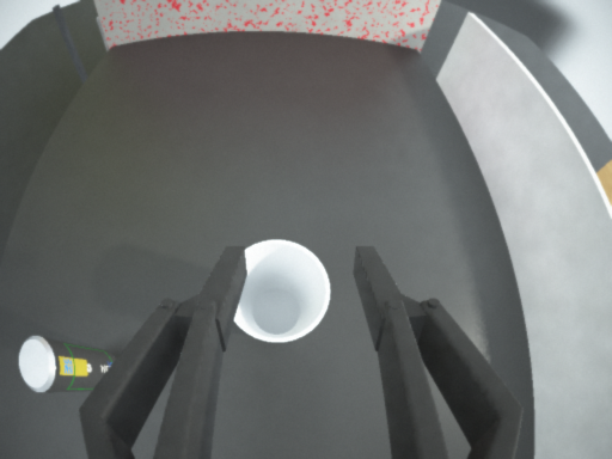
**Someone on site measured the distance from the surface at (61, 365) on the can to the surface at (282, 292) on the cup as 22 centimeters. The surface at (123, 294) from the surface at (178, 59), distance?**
45.5 centimeters

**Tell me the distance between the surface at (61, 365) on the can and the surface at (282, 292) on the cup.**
22 centimeters

